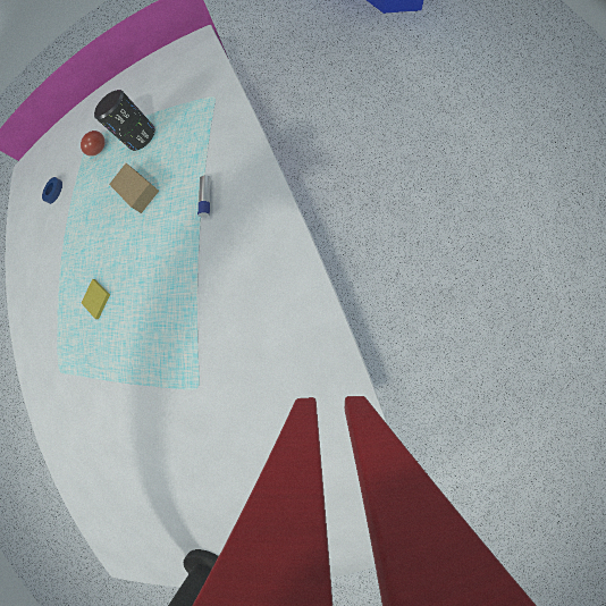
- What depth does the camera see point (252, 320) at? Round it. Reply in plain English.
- It's roughly 0.39 meters from the lens.
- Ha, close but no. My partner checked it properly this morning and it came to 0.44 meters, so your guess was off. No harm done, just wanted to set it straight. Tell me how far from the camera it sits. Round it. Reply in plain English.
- That's 0.44 meters.
